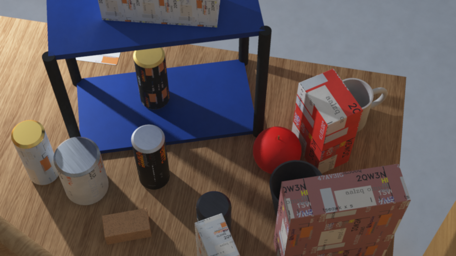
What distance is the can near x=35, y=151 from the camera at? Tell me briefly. 46.4 inches from the camera.
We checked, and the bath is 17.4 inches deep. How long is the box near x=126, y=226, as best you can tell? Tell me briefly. That's around 2.9 inches.
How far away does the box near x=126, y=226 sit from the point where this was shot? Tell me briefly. Maybe 47.3 inches.
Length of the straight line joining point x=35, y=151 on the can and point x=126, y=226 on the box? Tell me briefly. Looks like 7.4 inches.
